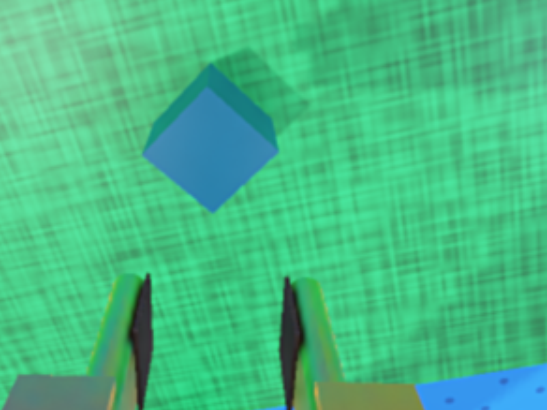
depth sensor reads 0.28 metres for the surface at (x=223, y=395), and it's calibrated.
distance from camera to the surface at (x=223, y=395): 0.28 metres
